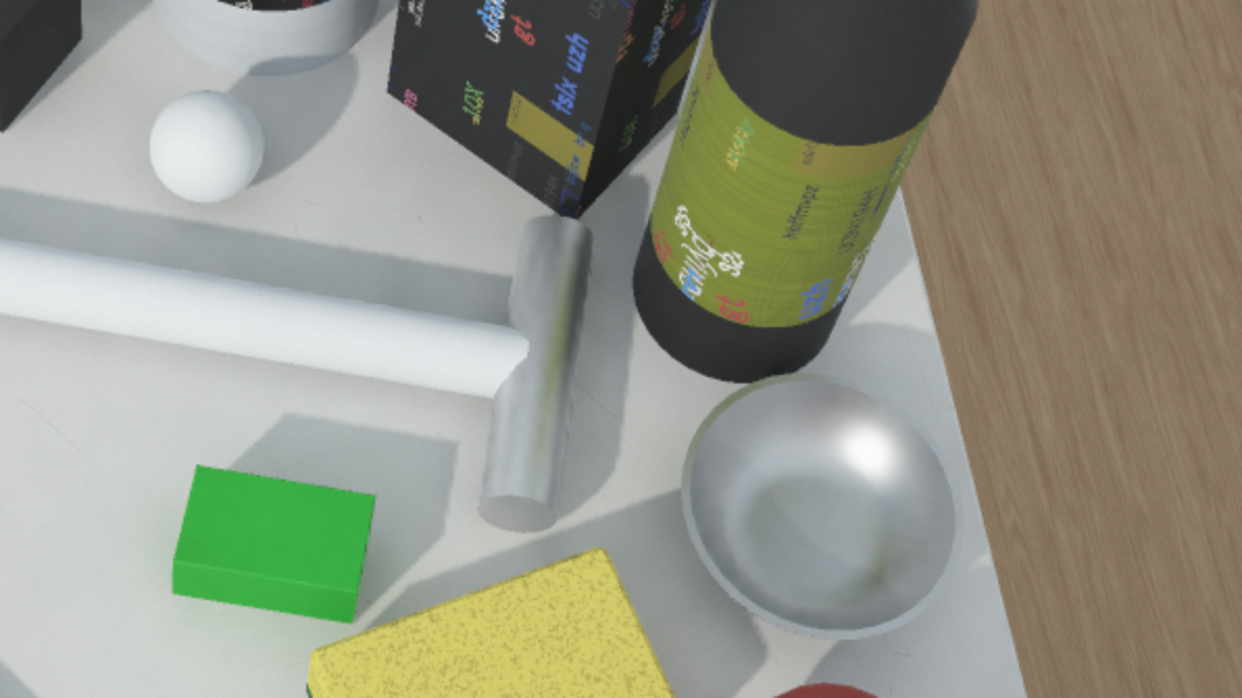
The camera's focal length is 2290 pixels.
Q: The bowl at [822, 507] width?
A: Around 9.5 cm, I'd say.
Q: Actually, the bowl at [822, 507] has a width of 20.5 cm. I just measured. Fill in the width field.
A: 20.5 cm wide.
